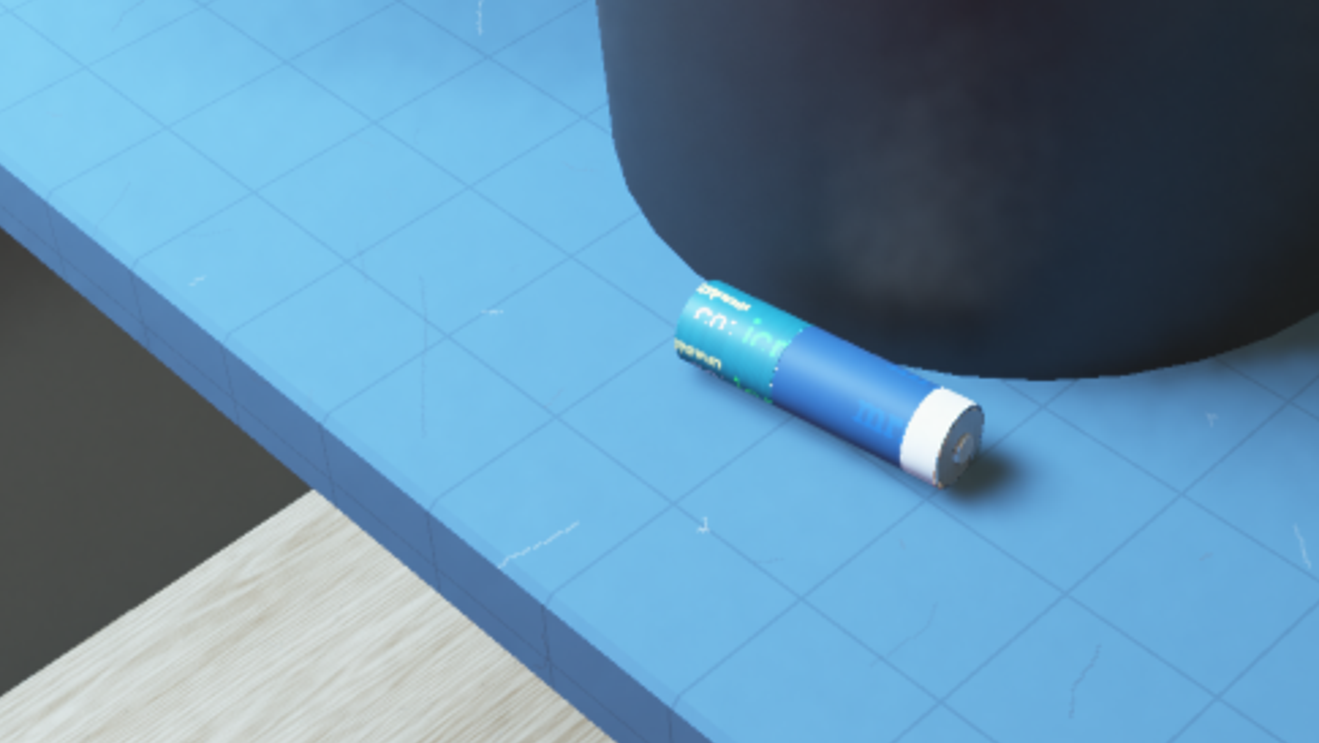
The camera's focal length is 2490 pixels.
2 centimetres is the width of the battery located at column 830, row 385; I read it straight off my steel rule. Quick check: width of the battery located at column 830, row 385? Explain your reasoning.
True size ≈ 2.0 cm, as given
There's nothing to calculate: the width is 2.0 cm.
